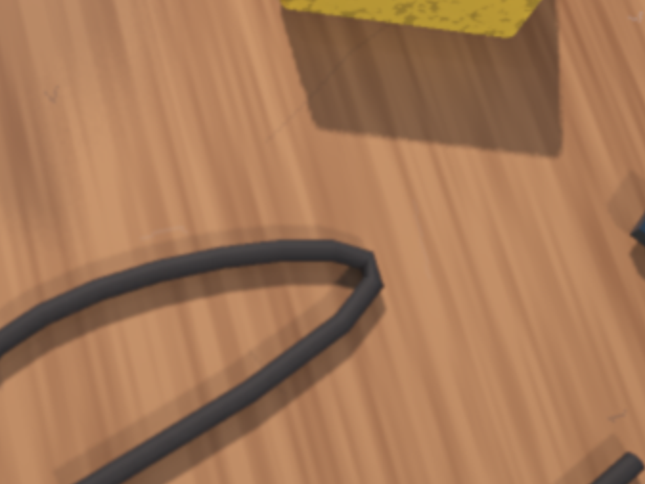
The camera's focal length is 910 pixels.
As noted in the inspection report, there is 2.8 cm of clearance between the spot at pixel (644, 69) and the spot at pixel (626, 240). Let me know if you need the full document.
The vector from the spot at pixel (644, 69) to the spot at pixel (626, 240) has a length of 2.8 cm.
